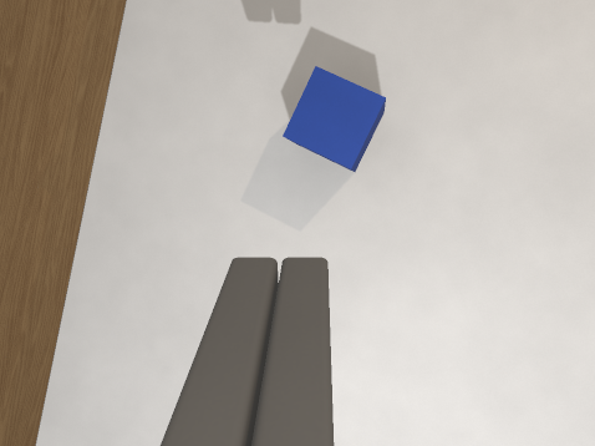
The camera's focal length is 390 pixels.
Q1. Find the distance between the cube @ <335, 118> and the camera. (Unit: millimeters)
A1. roughly 194 mm

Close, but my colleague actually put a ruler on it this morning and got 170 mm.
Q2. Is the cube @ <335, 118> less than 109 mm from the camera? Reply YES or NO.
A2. NO

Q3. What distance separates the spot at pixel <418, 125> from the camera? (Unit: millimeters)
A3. roughly 196 mm

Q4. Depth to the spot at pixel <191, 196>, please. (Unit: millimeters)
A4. roughly 224 mm

